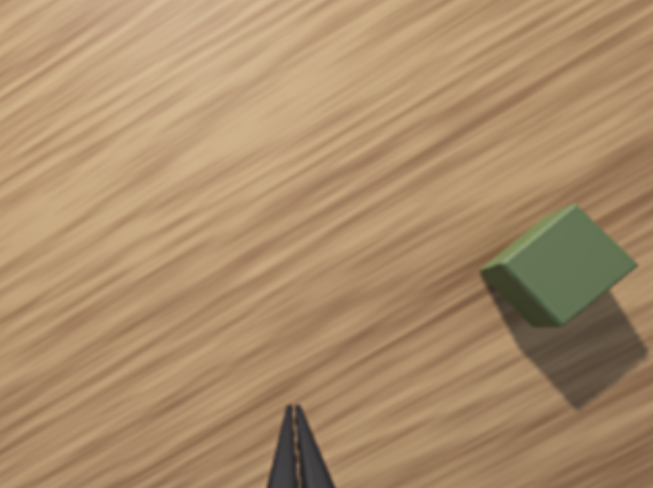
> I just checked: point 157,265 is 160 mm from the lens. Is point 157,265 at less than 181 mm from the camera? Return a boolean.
True
